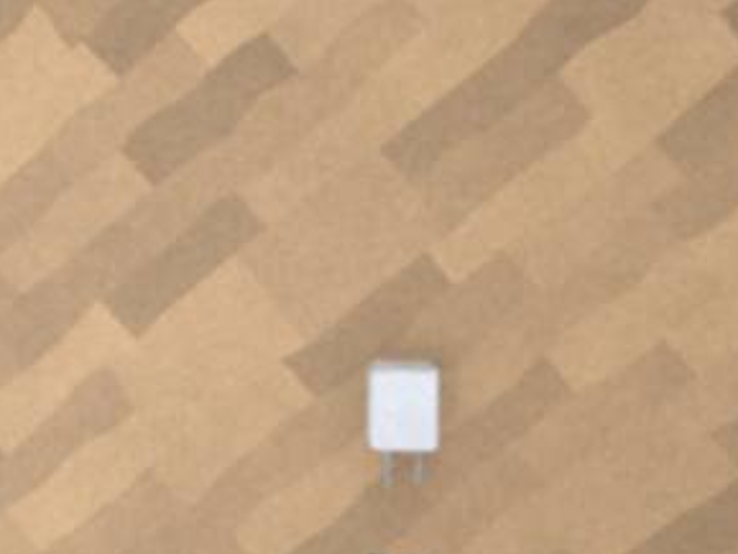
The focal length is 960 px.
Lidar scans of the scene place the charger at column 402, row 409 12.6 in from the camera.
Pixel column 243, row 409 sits 13.1 in from the camera.
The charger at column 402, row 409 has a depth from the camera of 12.6 in.
